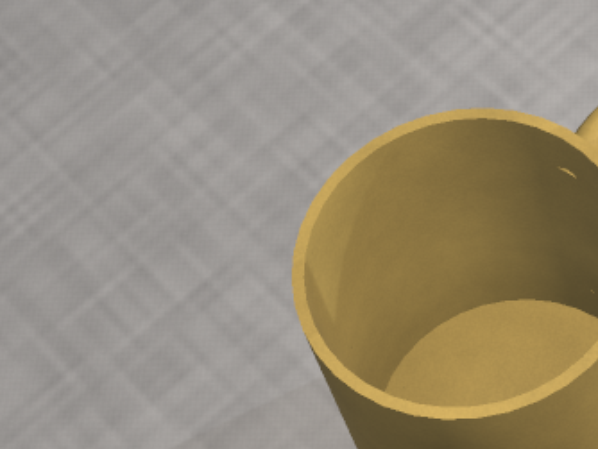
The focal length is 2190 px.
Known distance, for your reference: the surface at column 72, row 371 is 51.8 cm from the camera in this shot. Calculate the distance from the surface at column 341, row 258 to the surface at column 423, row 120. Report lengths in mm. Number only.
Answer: 34
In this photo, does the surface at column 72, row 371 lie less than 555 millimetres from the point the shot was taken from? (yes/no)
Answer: yes
